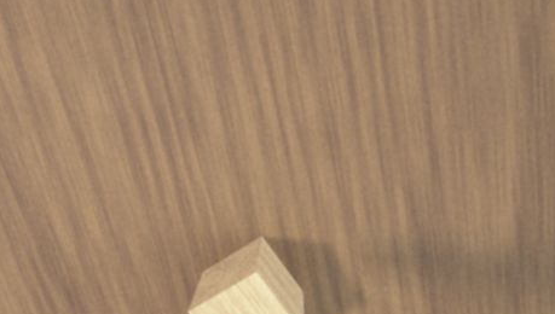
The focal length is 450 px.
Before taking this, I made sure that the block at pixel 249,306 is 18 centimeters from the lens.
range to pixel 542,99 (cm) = 19.2
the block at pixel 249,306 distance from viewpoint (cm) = 18
